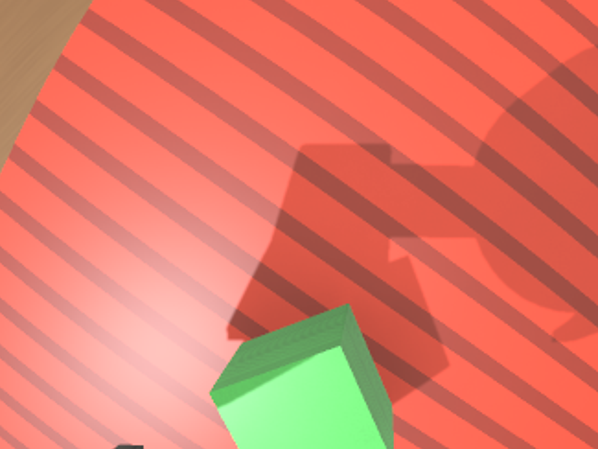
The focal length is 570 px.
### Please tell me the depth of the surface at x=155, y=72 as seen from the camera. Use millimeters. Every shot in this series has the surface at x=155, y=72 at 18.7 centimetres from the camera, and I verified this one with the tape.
187 millimeters

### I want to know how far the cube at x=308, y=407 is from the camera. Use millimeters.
153 millimeters

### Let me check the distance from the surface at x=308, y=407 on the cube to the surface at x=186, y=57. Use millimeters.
119 millimeters

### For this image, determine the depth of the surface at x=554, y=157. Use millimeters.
172 millimeters

